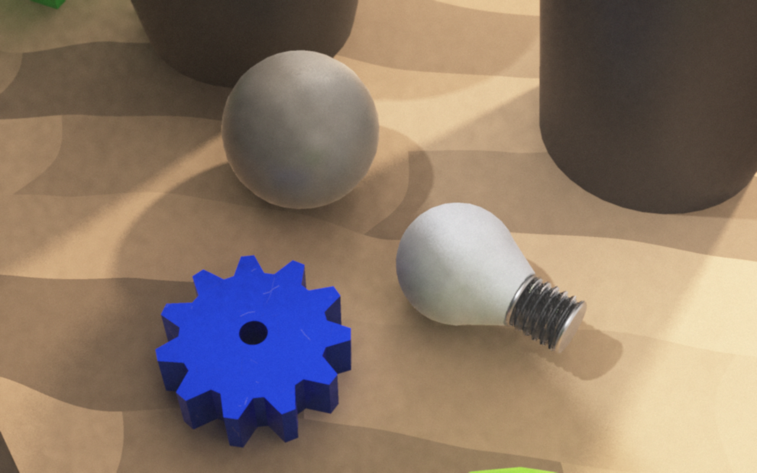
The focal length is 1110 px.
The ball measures 3.8 cm across.
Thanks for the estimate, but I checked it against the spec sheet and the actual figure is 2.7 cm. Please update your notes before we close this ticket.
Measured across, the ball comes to 2.7 cm.
